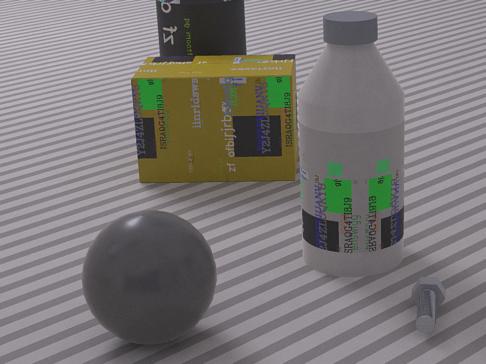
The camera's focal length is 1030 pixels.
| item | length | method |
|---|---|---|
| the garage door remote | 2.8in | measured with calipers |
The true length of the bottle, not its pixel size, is 5.9in.
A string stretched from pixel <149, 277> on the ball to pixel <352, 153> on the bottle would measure 5.5in.
